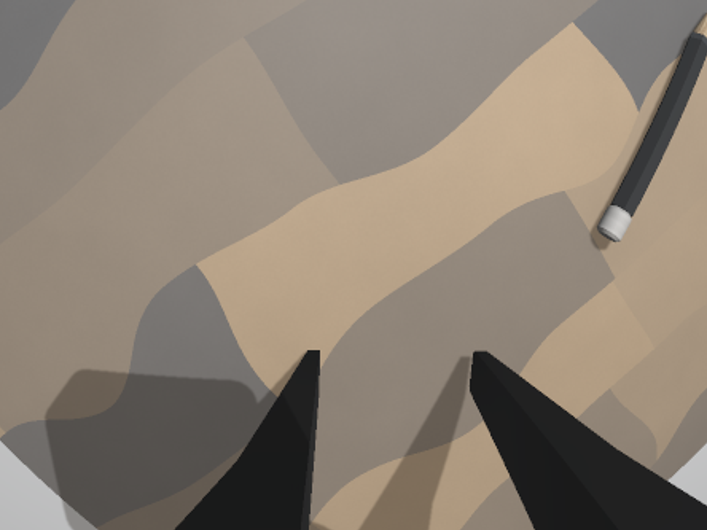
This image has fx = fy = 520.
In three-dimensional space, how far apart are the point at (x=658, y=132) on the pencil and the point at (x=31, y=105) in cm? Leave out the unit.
17.8

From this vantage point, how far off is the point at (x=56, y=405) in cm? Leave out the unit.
13.5

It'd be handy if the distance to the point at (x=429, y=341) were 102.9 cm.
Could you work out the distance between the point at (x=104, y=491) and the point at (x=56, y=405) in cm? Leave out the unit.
3.4

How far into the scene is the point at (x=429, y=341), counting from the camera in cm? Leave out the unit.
14.5

